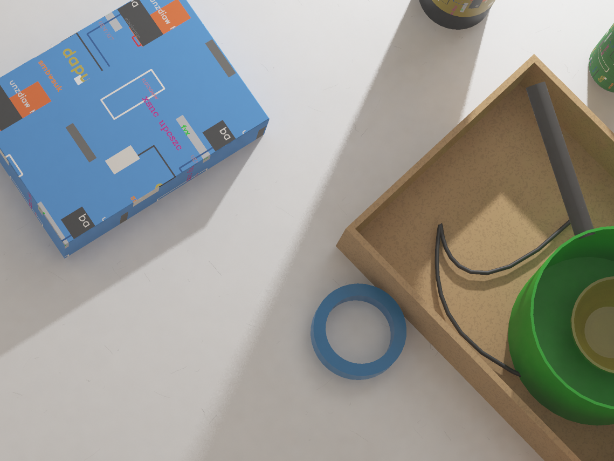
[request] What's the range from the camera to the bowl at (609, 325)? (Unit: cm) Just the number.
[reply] 212
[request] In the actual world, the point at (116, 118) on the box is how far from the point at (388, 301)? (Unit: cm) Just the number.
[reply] 36
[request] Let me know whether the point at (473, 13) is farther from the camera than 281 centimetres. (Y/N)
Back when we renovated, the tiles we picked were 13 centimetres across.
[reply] N
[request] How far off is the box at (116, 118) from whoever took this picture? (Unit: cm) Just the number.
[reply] 206
